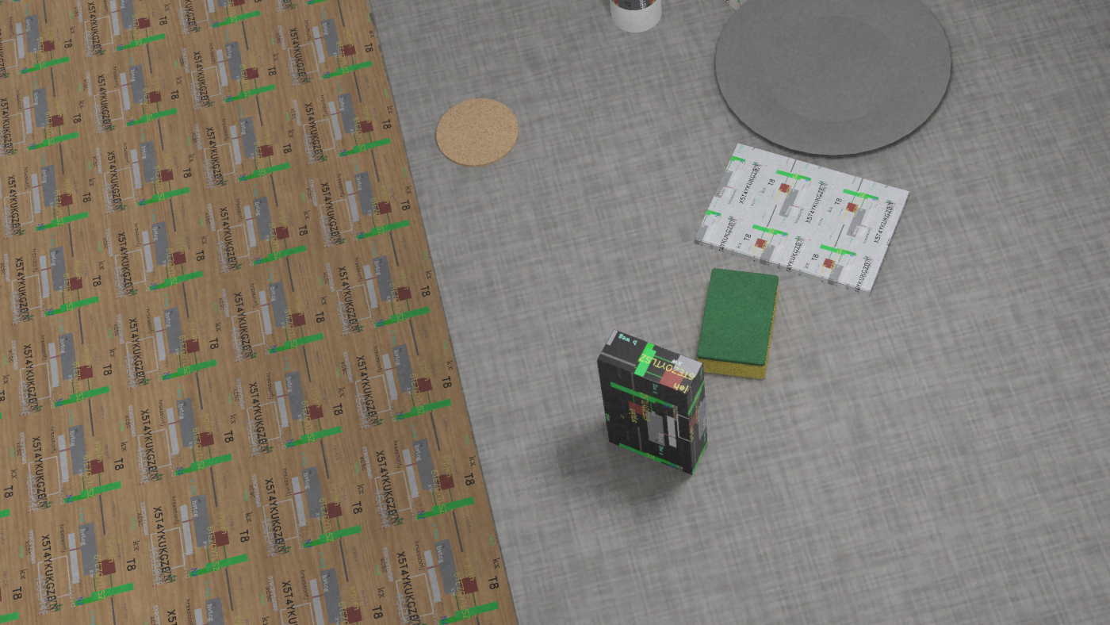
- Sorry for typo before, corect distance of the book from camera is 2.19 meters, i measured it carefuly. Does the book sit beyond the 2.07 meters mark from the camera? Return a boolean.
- True
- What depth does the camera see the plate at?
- 2.3 meters.
